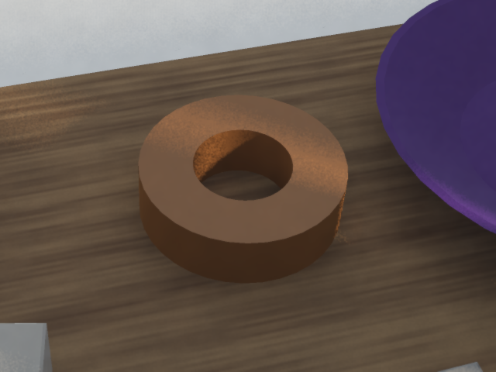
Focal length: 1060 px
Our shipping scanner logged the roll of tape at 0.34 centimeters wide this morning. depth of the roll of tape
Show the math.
0.34 centimeters can't be right, so I'll go by the picture.
Physical span ~ 6.4 cm
Endpoints: (139, 172), (342, 206)
Apparent span = sqrt((342 - 139)**2 + (206 - 172)**2) = 206 px
Depth = focal length * physical span / apparent span = 1060 * 6.4 / 206 = 32.9 cm
